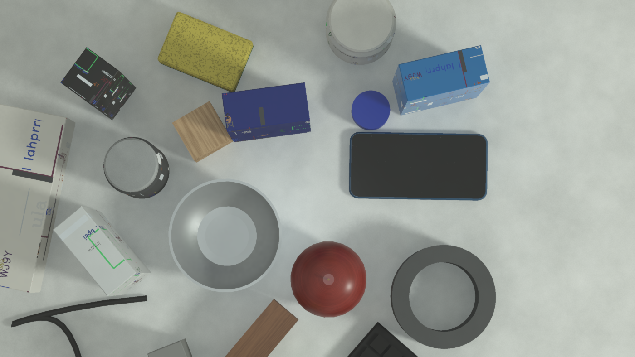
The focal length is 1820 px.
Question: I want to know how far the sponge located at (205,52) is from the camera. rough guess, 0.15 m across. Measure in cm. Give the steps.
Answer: True size ≈ 6.1 cm
Endpoints: (195, 77), (215, 26)
Size in pixels = sqrt((215 - 195)^2 + (77 - 26)^2) = 55 px
Depth = focal length * true size / size in pixels = 1820 * 6.1 / 55 = 201.9 cm
